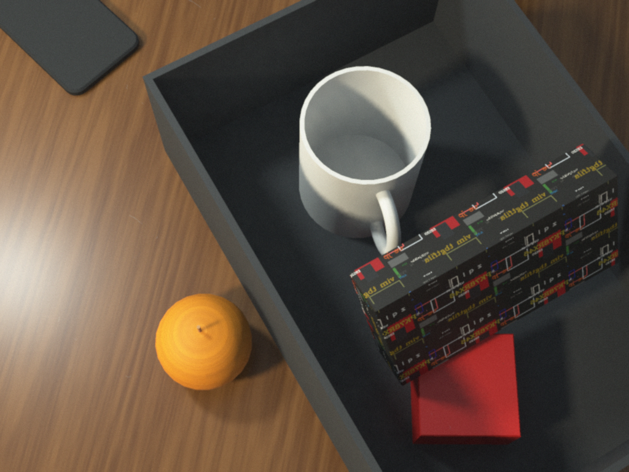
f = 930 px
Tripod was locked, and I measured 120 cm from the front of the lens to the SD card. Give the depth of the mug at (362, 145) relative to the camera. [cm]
75.5
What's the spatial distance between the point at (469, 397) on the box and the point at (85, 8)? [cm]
45.2
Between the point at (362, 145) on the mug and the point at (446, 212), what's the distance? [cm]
8.7
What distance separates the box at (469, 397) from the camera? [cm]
64.8
